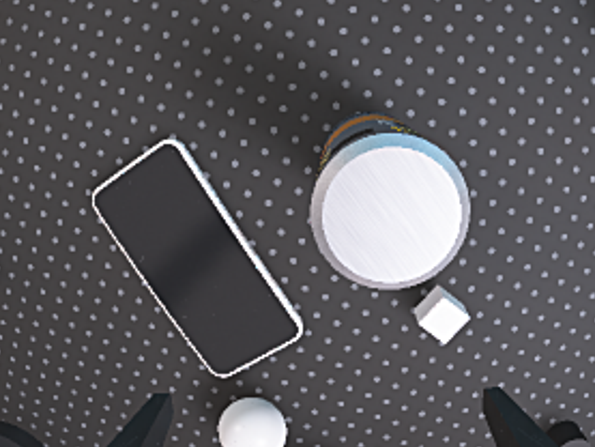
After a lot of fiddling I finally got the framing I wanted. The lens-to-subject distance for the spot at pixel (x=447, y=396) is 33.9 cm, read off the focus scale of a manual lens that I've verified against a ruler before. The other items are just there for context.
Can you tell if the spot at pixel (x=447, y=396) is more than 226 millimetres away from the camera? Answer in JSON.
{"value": true}
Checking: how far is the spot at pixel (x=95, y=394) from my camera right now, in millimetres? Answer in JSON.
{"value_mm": 359}
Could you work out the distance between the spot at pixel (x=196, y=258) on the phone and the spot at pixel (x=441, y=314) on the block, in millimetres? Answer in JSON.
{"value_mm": 144}
